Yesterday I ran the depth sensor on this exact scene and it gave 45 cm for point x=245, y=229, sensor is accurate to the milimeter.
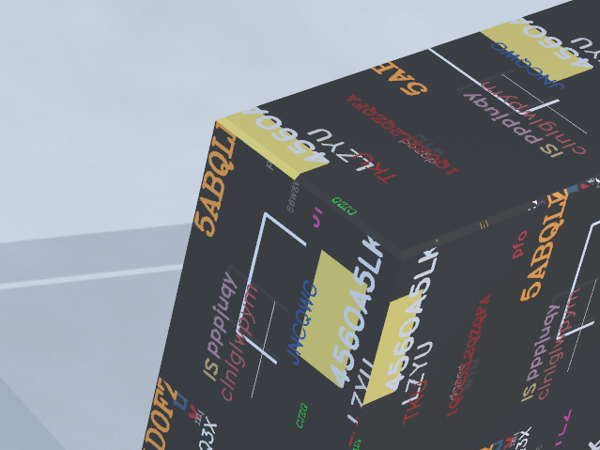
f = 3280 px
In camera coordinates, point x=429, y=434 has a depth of 46 cm.
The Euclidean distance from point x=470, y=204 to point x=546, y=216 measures 1.3 cm.
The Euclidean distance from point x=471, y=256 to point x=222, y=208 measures 3.6 cm.
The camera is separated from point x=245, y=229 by 45 cm.
